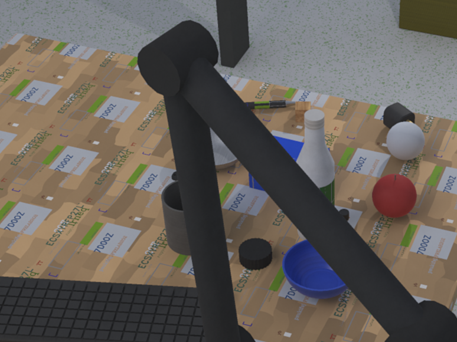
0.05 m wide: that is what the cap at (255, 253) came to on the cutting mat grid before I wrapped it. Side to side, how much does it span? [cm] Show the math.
Physical size ≈ 5.0 cm (from the question)
So the width is 5.0 cm.
